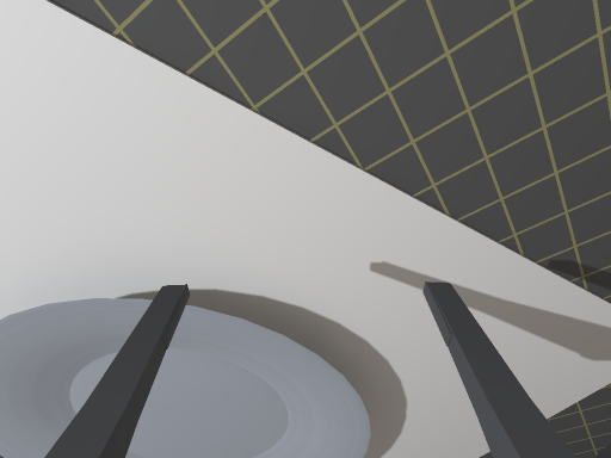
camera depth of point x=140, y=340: 8.3cm.
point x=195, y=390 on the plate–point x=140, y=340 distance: 15.4cm.
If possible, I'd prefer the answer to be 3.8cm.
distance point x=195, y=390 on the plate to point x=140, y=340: 15.4cm.
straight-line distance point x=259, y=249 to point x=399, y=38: 10.4cm.
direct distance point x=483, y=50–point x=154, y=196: 14cm.
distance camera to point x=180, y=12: 10.8cm.
